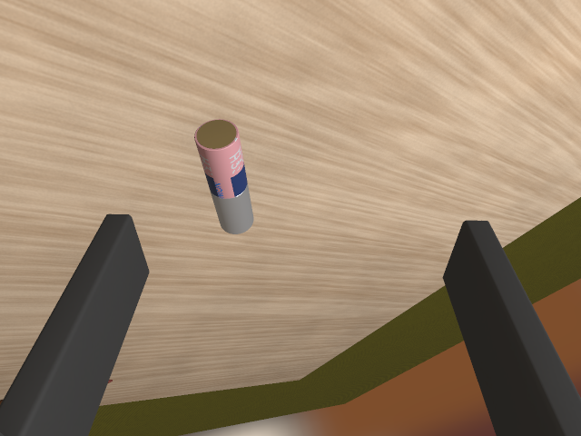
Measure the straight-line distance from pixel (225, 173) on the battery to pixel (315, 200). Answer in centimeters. 6.3 centimetres
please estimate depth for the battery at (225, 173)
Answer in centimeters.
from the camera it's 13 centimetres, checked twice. 13 centimetres
